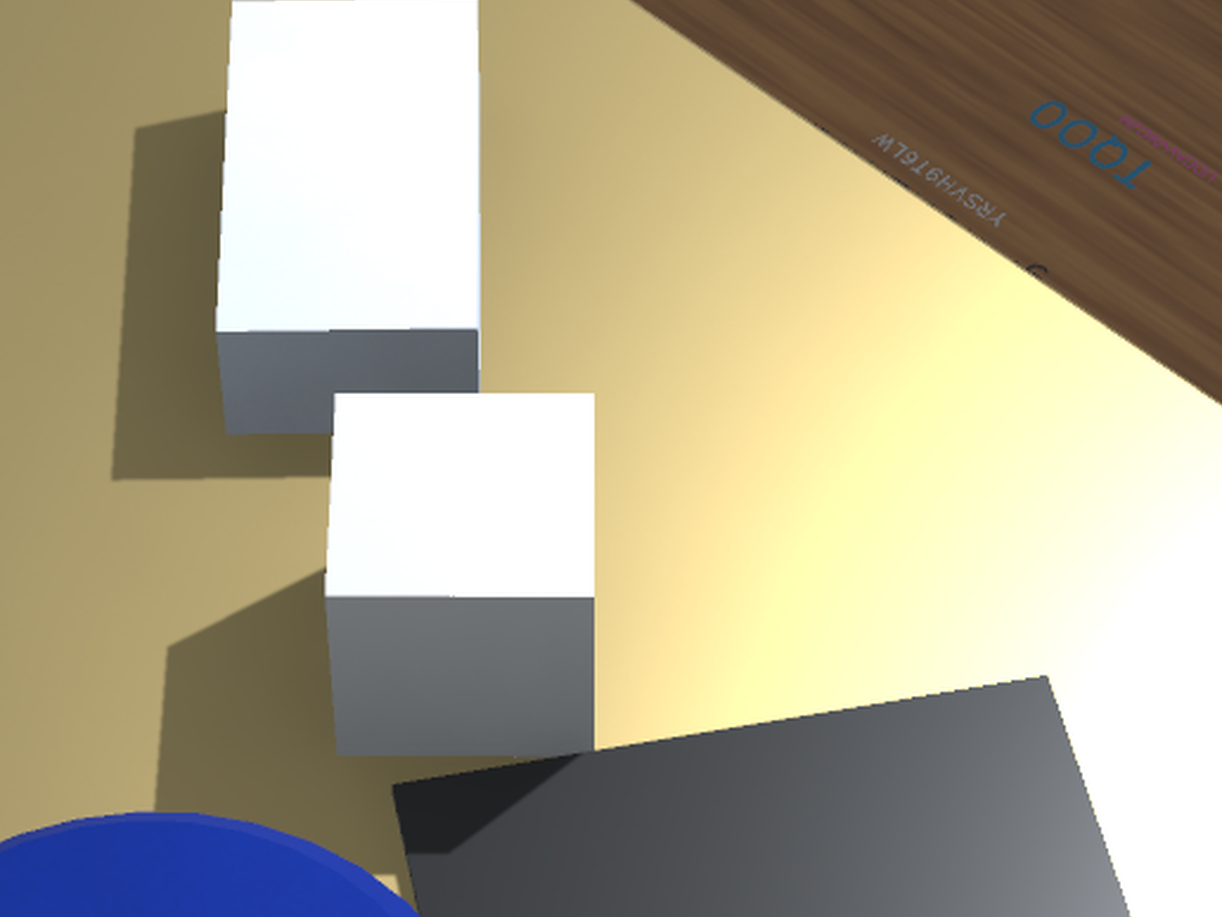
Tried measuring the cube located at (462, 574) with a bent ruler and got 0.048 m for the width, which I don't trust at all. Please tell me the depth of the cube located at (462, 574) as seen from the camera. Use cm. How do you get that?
Actual size ≈ 3.5 cm
Edge pixels: (327, 574), (593, 574)
Apparent size = 593 − 327 = 266 px
Focal length ≈ 4360 px
Distance = focal length × actual size ÷ apparent size = 4360 × 3.5 ÷ 266 = 57.4 cm
